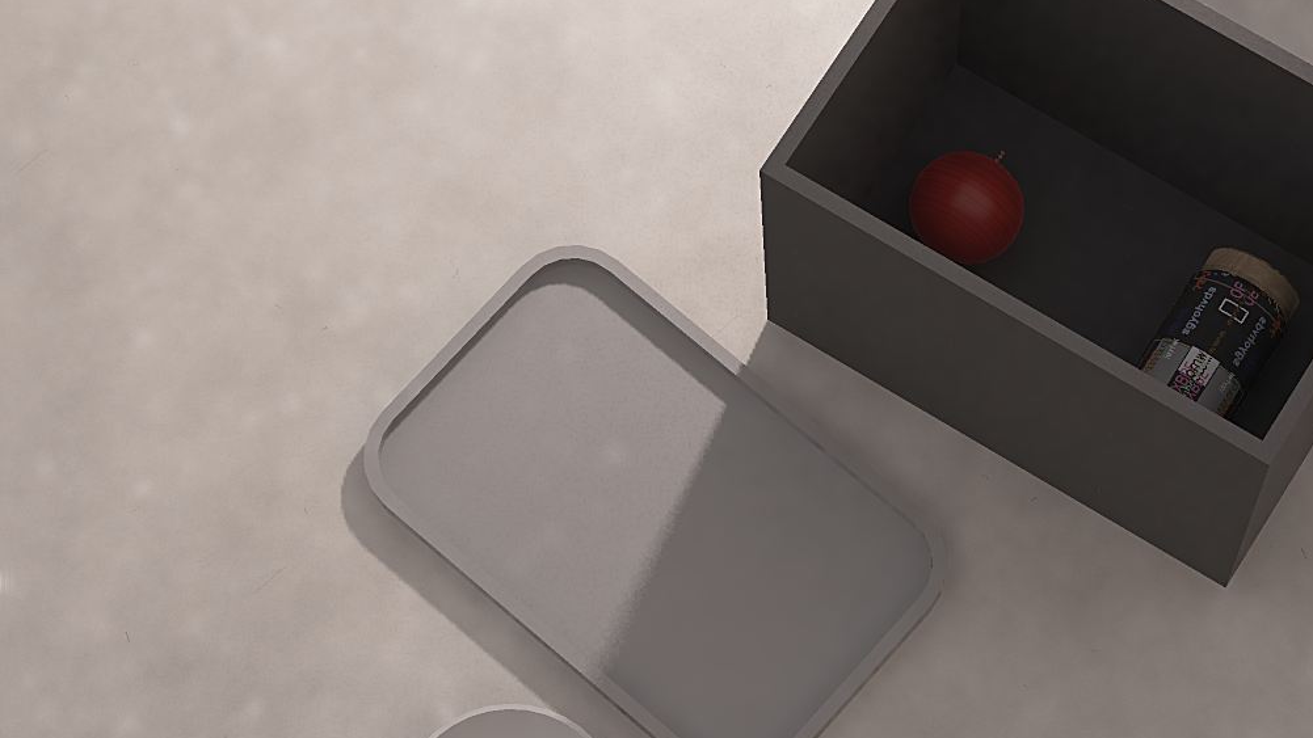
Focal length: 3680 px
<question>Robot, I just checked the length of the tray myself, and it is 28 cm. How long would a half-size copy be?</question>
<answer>That would be 14 cm.</answer>
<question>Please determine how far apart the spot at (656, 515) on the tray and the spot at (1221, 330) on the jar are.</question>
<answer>I get 30 cm.</answer>
